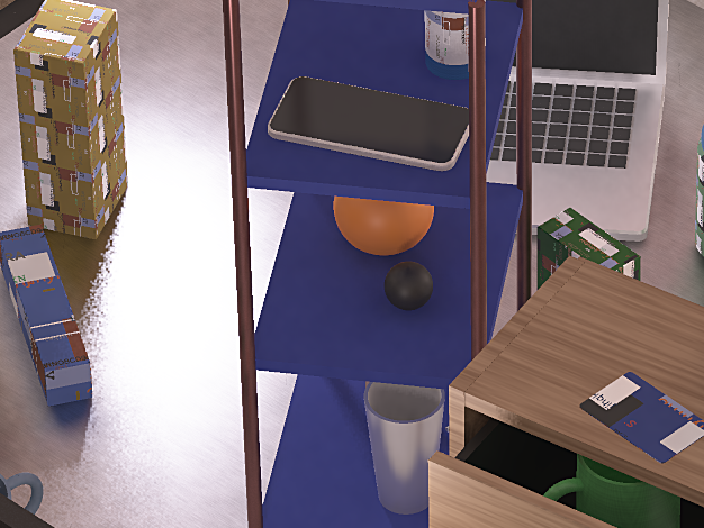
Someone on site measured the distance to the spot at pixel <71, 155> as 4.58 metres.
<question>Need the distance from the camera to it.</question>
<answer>4.58 metres</answer>
